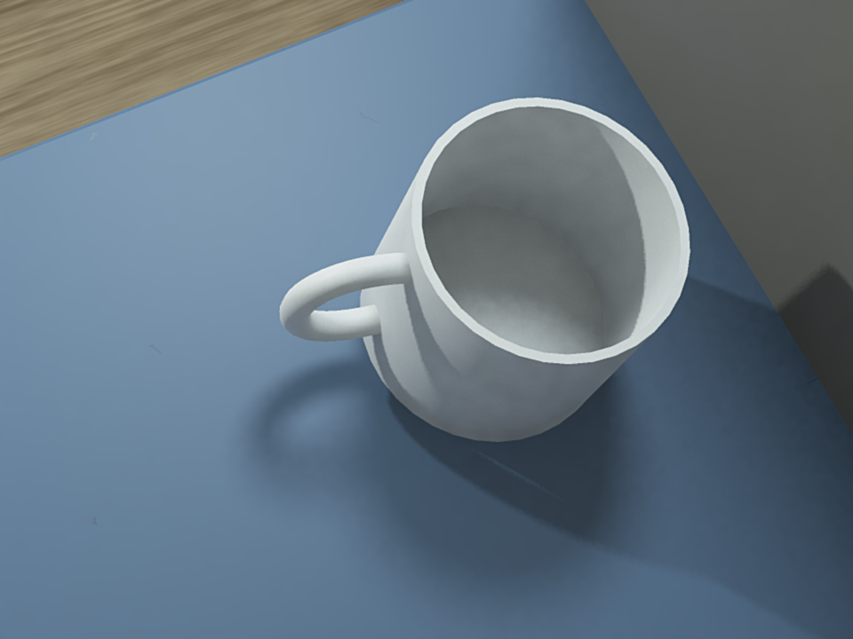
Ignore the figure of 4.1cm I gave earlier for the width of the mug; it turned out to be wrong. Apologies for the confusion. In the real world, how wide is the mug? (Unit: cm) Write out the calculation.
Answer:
Distance from the camera ≈ 60.6 cm
Endpoints: (391, 392), (639, 141)
Span in pixels = √((639 − 391)² + (392 − 141)²) = 353 px
Focal length ≈ 1840 px
Physical span = distance from the camera × span in pixels / focal length = 60.6 × 353 / 1840 = 11.6 cm
